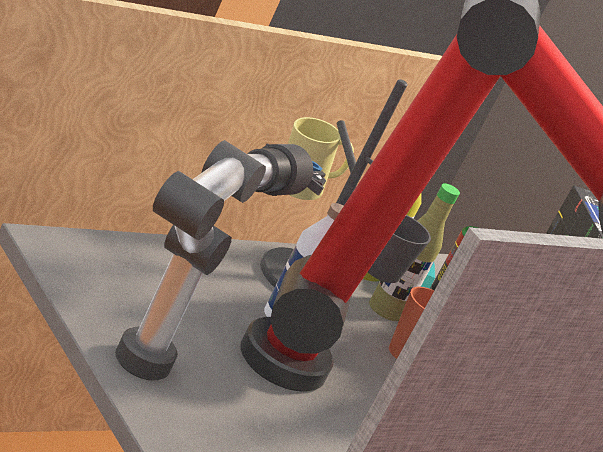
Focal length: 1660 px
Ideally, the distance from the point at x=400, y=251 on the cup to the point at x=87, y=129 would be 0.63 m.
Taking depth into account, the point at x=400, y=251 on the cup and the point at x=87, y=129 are 0.57 m apart.
